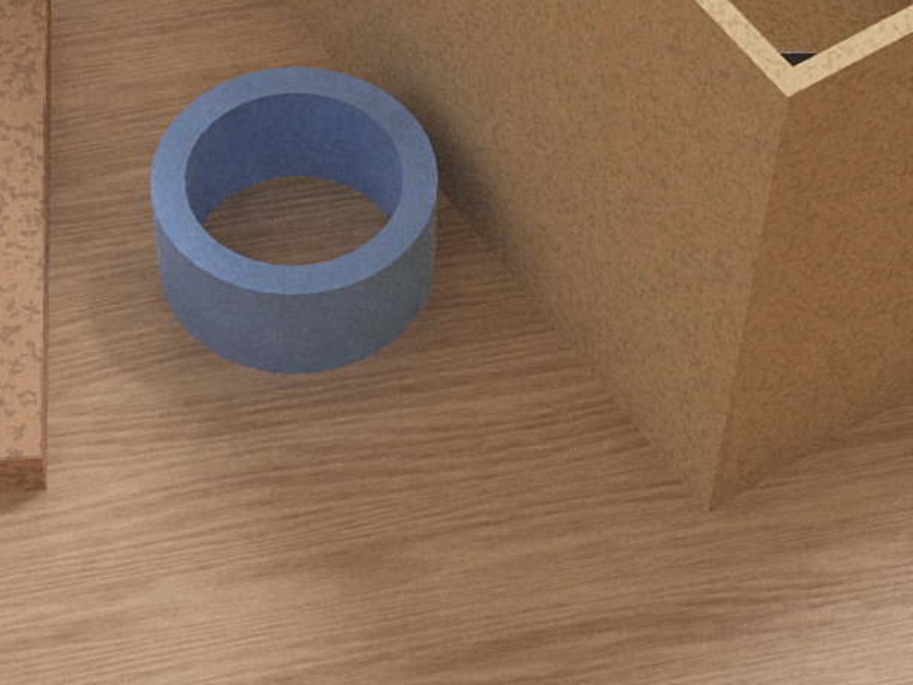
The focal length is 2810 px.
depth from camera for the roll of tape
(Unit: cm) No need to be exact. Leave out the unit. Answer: 102
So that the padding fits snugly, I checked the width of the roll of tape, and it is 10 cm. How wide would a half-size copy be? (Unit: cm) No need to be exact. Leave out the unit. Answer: 5
